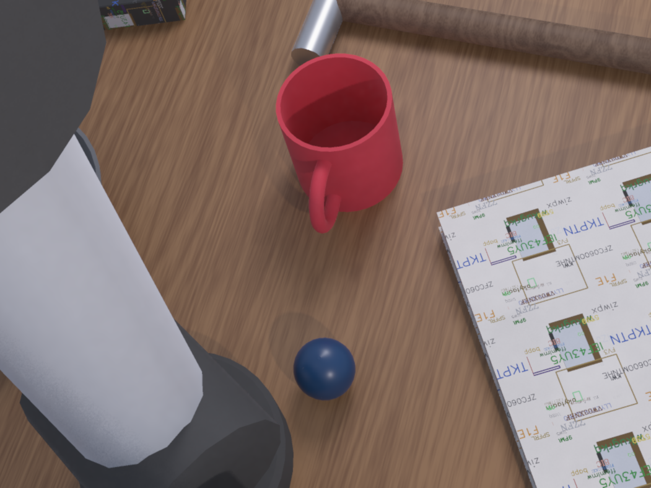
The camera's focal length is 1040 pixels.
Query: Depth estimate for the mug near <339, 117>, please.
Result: 76.3 centimeters
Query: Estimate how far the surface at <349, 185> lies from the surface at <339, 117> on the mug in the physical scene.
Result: 7.8 centimeters
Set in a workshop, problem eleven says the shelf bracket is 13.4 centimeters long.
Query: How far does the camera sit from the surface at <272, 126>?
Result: 78.1 centimeters
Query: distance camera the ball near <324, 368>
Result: 64.7 centimeters
